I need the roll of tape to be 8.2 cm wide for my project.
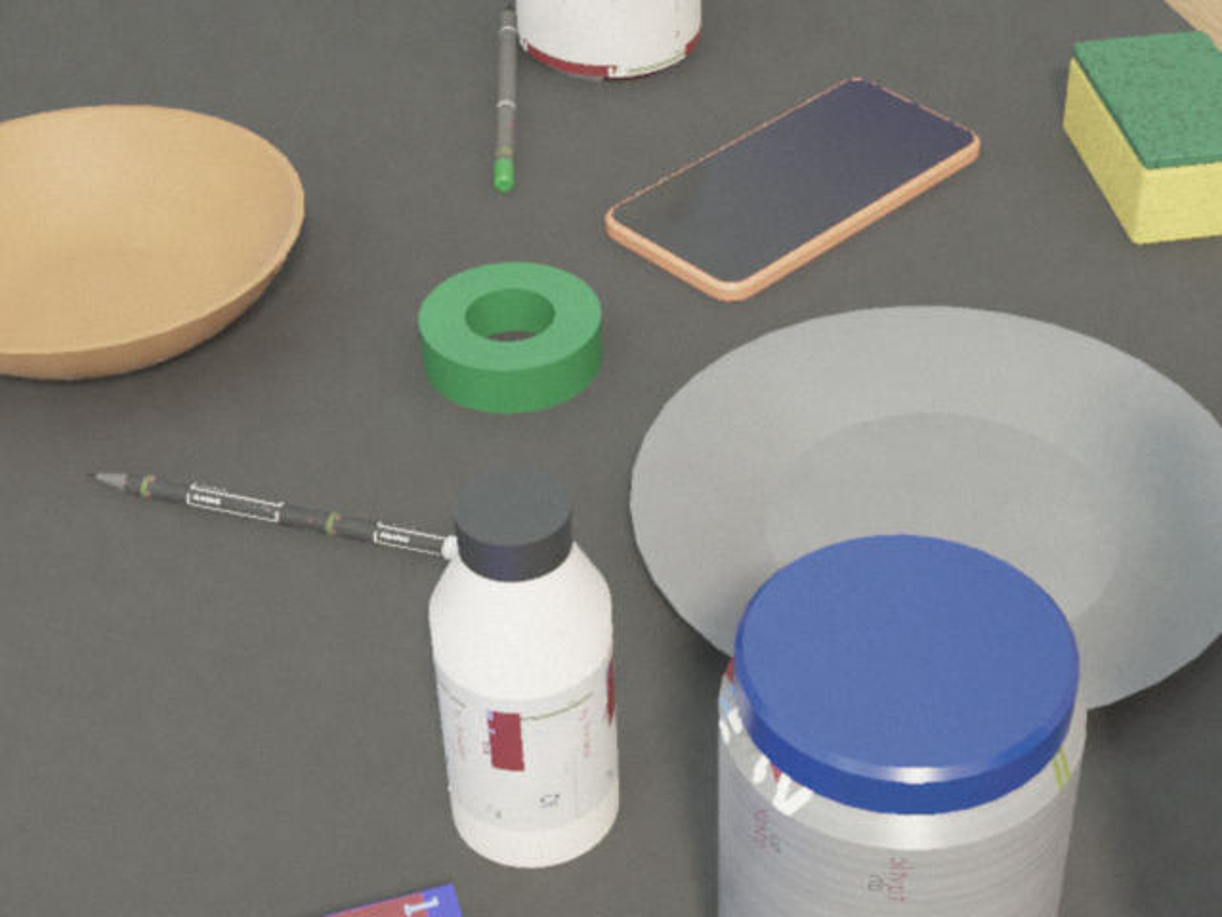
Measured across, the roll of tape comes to 6.3 cm.
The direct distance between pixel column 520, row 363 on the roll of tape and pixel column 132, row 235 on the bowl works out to 18.4 cm.
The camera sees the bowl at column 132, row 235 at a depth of 83.6 cm.
